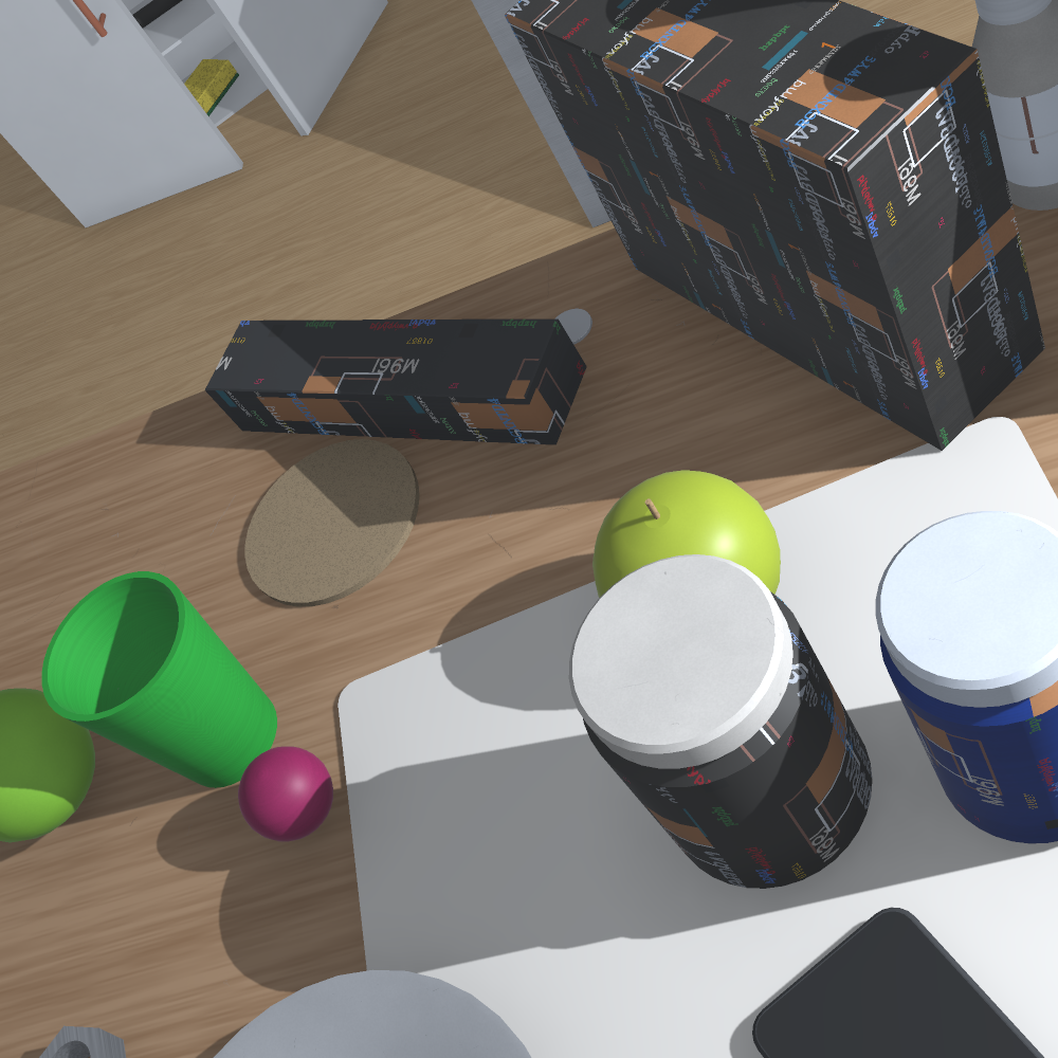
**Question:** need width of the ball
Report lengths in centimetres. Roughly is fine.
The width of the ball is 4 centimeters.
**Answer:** 4 centimeters

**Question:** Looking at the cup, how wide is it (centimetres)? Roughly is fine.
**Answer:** Approximately 7 centimeters

